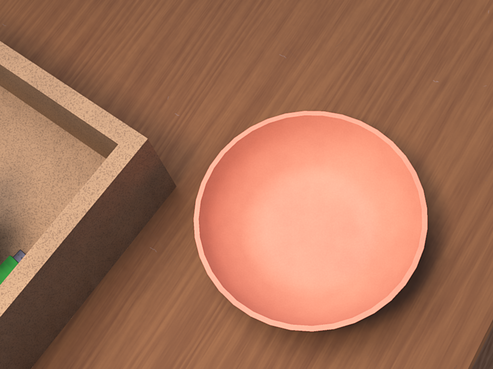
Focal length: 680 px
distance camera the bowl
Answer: 43.6 cm.
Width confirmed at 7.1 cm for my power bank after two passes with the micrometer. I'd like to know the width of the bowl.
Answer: 13.7 cm.
